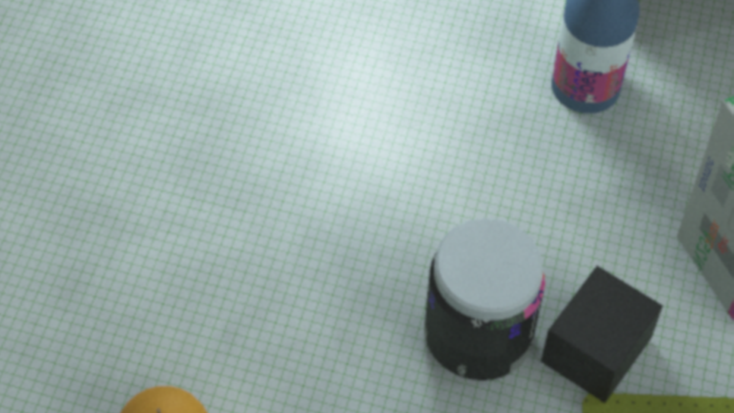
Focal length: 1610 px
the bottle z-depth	1.18 meters.
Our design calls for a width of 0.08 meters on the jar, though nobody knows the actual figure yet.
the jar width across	0.07 meters.
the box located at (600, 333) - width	0.06 meters.
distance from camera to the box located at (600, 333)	1.09 meters.
